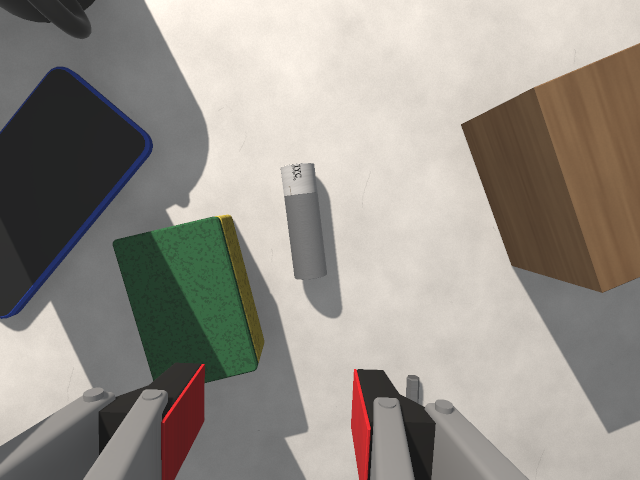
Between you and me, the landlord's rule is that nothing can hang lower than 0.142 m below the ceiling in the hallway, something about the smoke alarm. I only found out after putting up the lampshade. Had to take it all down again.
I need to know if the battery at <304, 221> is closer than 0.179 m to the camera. no
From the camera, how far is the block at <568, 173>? 0.164 m
